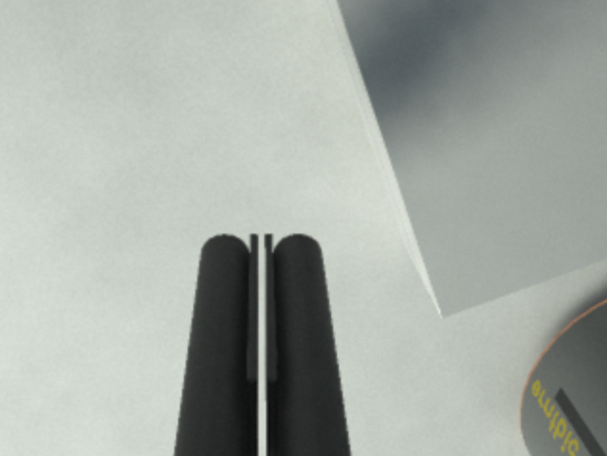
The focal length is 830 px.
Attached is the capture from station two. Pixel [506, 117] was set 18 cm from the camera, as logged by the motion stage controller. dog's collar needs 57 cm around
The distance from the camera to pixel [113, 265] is 22.4 cm.
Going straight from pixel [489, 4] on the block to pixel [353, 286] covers 9.5 cm.
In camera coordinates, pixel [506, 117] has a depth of 18 cm.
